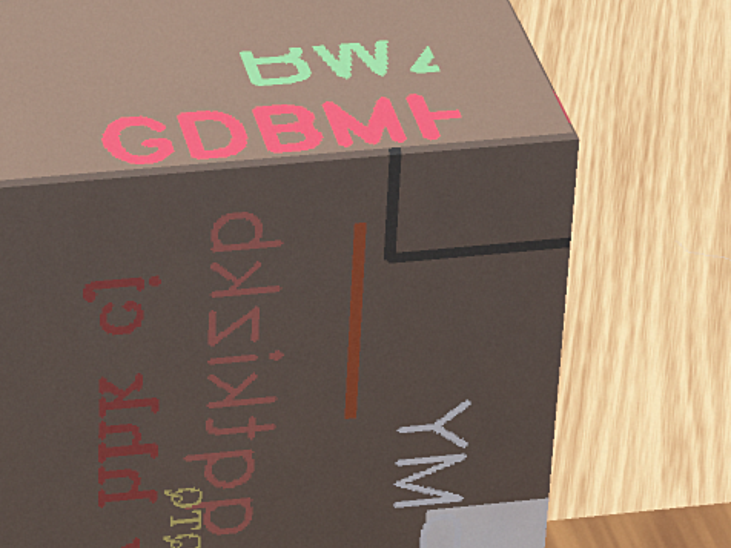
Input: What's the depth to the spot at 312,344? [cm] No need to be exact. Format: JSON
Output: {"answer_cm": 65}
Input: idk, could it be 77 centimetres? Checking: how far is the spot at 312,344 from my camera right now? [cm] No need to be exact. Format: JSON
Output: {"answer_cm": 65}
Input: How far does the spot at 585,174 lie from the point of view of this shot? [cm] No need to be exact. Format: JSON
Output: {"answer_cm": 102}
